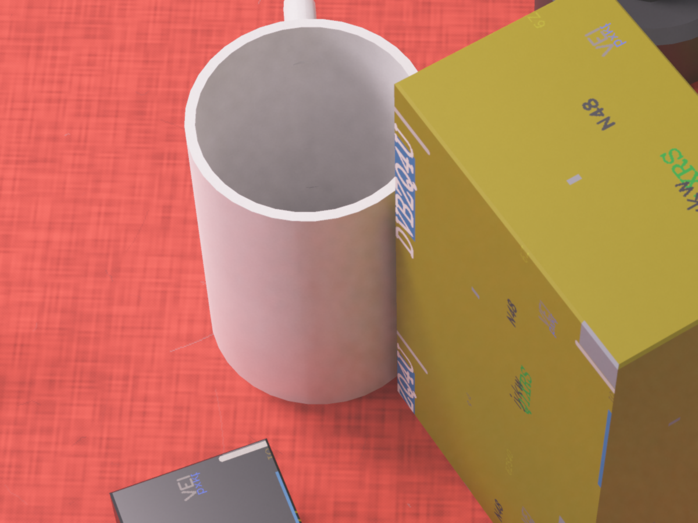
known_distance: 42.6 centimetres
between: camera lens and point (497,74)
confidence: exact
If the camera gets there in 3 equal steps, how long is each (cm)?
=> 14.2 centimetres
